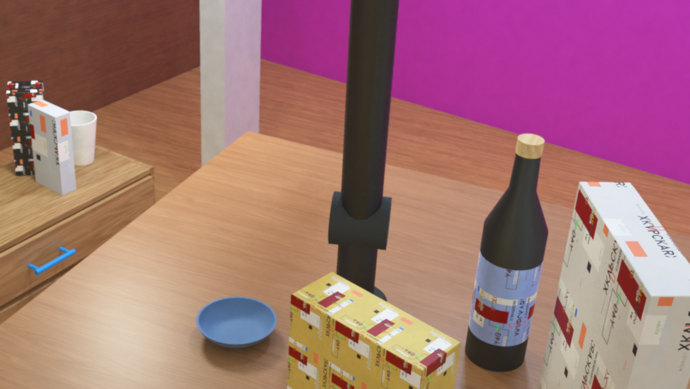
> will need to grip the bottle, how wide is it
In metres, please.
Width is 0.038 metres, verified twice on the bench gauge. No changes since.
0.038 metres.
